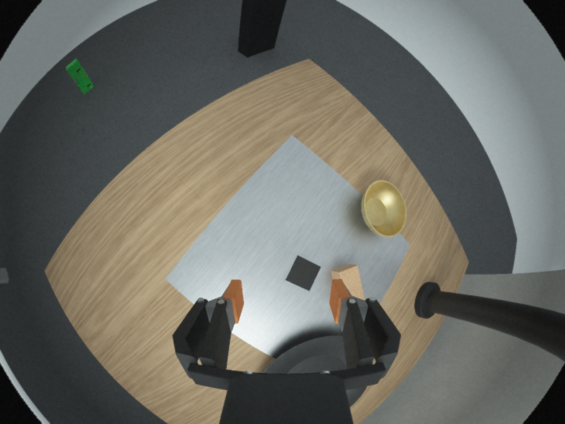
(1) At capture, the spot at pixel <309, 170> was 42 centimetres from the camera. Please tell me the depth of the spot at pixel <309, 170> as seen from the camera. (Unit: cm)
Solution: 42
